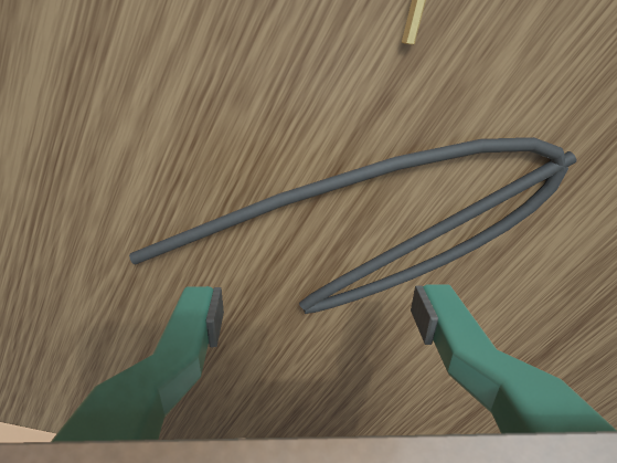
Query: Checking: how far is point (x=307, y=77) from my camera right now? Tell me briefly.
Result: The z-distance from the camera to point (x=307, y=77) is 0.117 m.
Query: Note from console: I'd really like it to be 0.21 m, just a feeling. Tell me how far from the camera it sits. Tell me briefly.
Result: The camera depth at point (x=307, y=77) is 0.117 m.
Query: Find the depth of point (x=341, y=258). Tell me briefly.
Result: Point (x=341, y=258) has a depth from the camera of 0.152 m.
